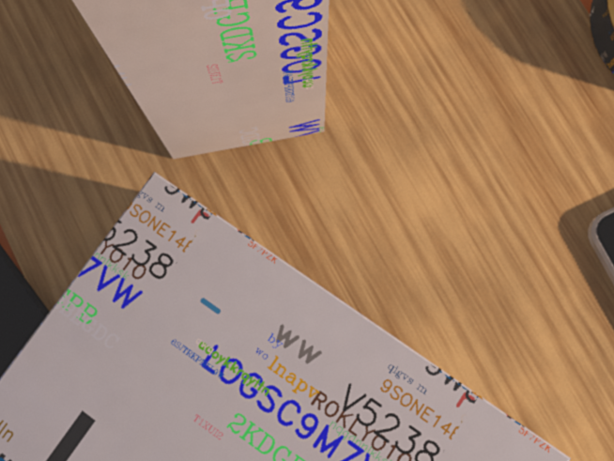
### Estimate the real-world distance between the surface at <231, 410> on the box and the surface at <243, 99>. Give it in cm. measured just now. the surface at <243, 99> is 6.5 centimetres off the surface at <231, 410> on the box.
6.5 centimetres

